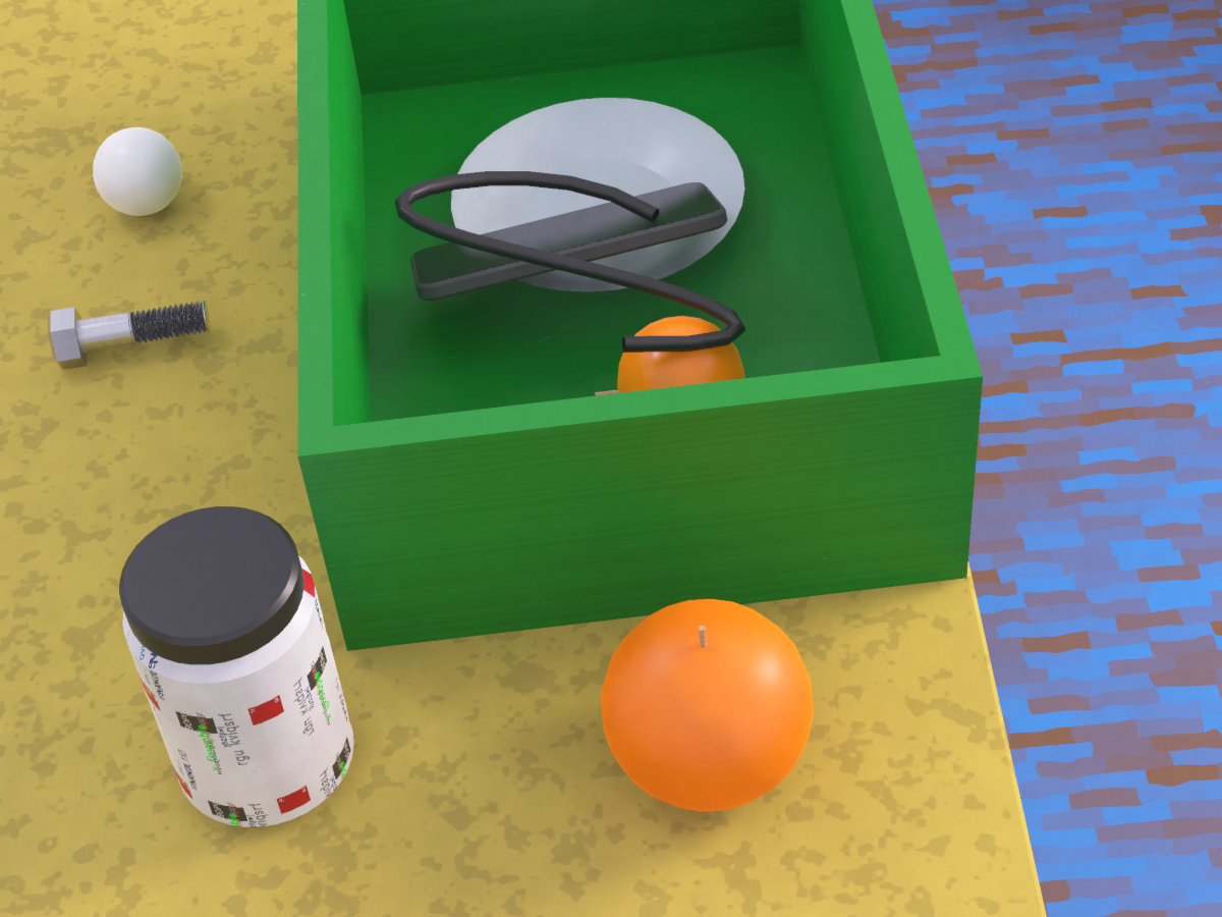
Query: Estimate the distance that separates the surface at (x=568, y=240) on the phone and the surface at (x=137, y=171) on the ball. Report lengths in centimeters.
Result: 23 centimeters
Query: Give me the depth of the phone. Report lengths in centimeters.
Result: 100 centimeters
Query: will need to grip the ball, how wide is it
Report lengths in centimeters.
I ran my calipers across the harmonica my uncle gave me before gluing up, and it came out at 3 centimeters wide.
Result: 4 centimeters
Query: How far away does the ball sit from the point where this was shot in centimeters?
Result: 109 centimeters
